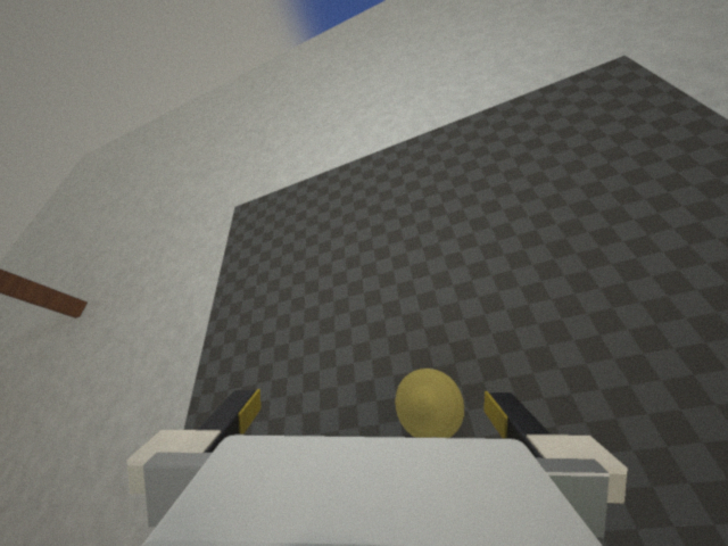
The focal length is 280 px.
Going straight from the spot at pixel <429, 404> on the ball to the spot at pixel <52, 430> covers 2299 mm.
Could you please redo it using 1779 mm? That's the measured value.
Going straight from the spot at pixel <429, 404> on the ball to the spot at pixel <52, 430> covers 1779 mm.
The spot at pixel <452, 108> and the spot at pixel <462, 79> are 243 mm apart.
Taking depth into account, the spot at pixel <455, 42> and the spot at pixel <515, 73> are 568 mm apart.
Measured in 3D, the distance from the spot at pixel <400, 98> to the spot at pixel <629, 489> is 1787 mm.
